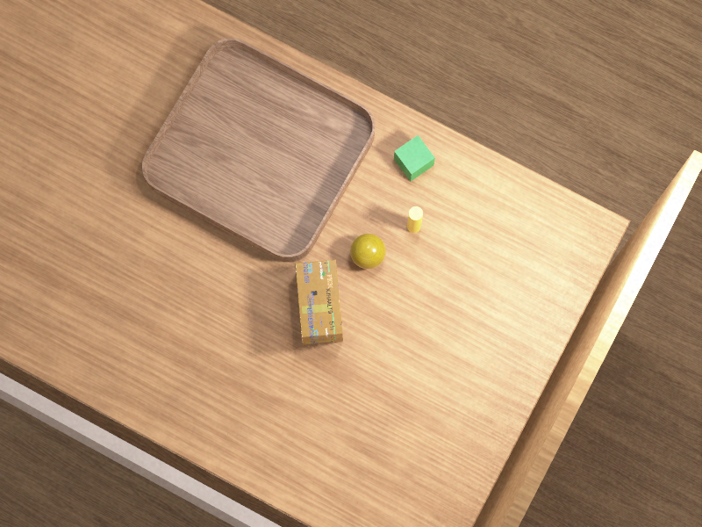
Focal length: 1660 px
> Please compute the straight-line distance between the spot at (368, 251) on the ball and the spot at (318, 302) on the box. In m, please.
approximately 0.12 m
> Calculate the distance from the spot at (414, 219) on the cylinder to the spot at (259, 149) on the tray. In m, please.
approximately 0.3 m
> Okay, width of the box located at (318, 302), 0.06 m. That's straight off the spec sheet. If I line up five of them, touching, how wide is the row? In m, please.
0.3 m
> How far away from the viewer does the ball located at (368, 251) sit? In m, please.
approximately 2.5 m
